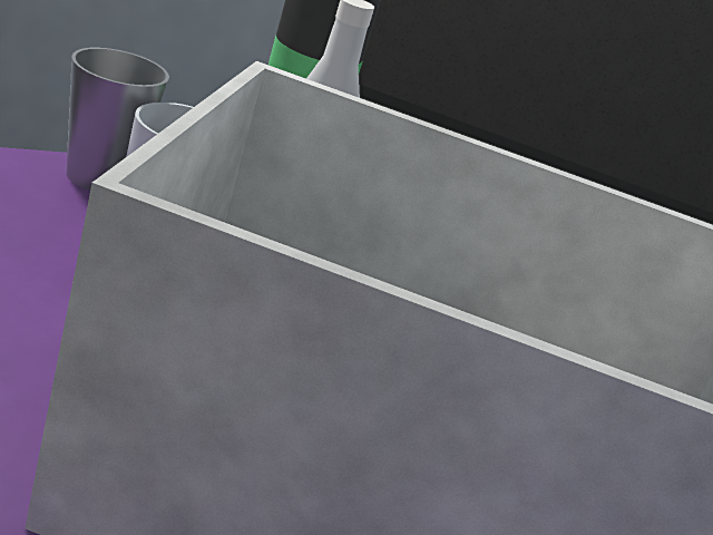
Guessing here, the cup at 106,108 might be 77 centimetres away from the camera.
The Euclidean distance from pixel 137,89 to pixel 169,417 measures 46 centimetres.
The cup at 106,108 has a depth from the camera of 94 centimetres.
